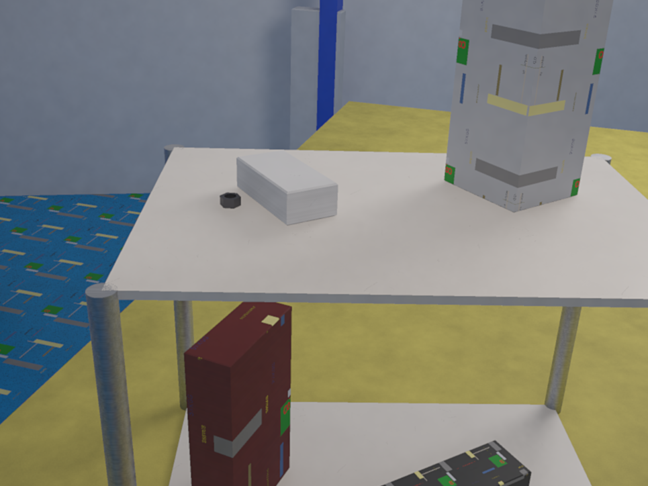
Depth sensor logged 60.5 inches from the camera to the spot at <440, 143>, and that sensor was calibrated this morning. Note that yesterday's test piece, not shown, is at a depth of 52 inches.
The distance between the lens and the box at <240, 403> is 21.3 inches.
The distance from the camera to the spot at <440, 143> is 60.5 inches.
